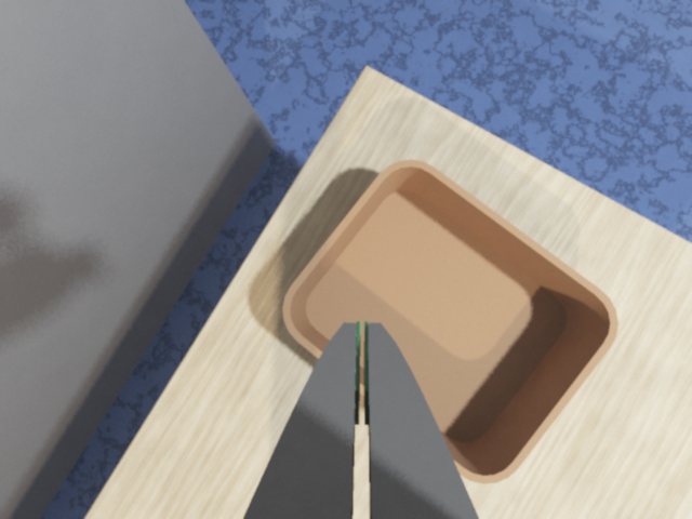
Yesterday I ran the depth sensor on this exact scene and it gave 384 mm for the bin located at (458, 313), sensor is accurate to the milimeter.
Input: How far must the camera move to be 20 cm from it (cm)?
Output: That would be 18.4 cm.
